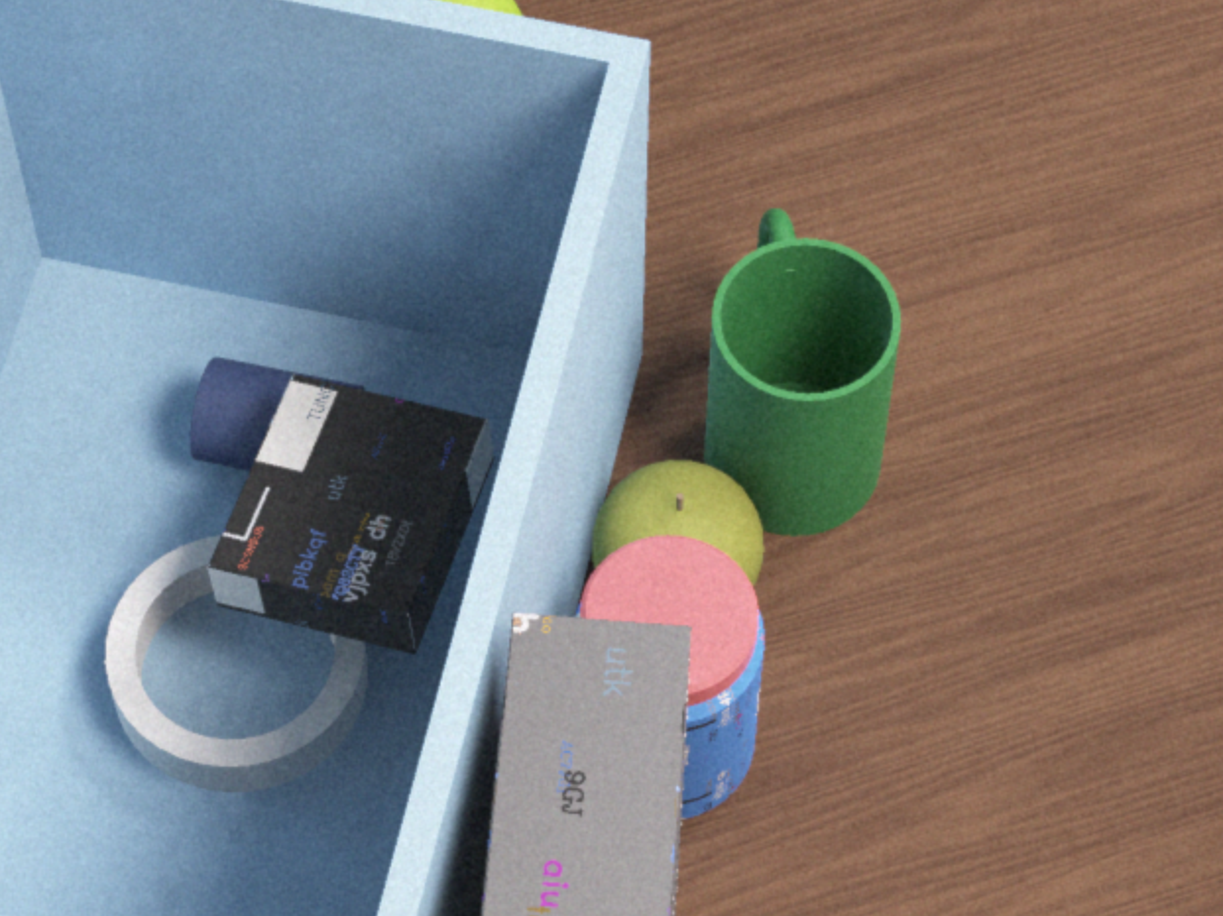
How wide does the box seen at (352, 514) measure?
0.3ft
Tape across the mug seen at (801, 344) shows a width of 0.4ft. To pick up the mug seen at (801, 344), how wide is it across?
0.4ft
